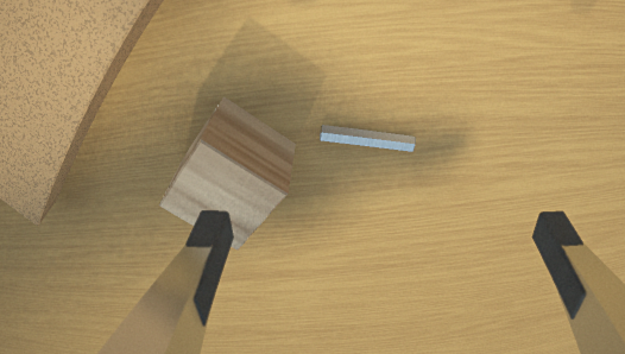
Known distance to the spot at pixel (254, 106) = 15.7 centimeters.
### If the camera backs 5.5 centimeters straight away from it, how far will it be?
21.2 centimeters.

